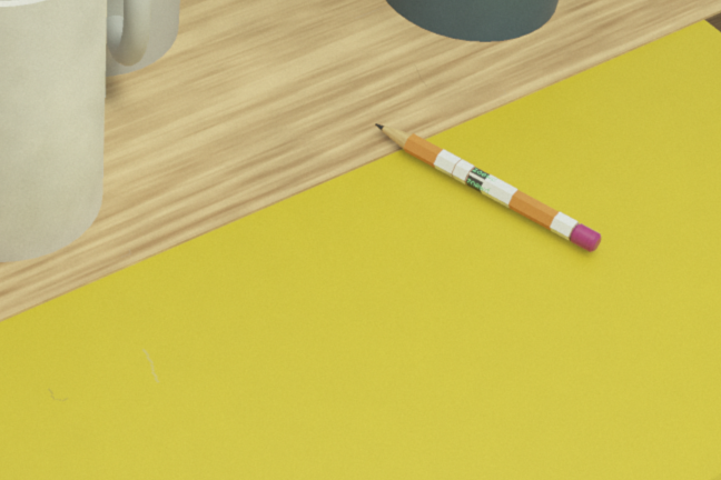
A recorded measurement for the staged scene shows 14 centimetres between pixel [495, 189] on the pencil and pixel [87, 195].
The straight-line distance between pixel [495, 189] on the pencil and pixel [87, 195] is 14 centimetres.
